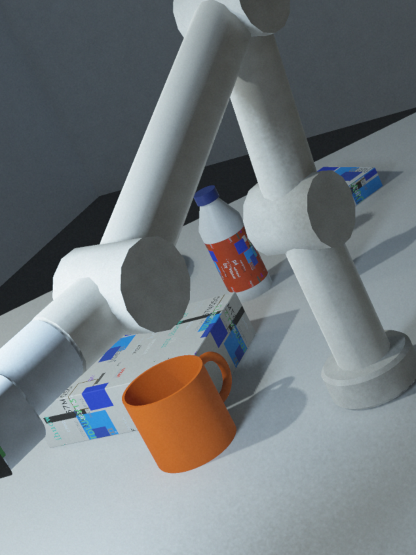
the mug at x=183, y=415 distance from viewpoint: 114 cm
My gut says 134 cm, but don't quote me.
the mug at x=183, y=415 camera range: 114 cm
